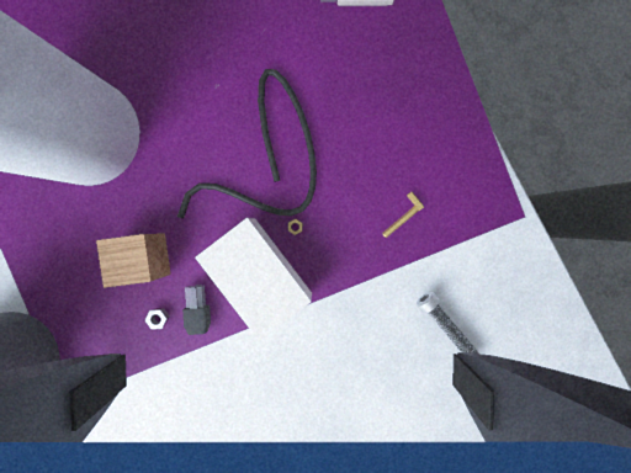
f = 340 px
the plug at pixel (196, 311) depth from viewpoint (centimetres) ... 24.1
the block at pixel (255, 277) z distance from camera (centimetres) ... 22.2
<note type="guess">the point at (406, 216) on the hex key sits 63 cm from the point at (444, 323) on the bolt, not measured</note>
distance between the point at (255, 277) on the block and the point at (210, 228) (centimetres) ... 5.8
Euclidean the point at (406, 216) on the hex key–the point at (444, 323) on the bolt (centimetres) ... 8
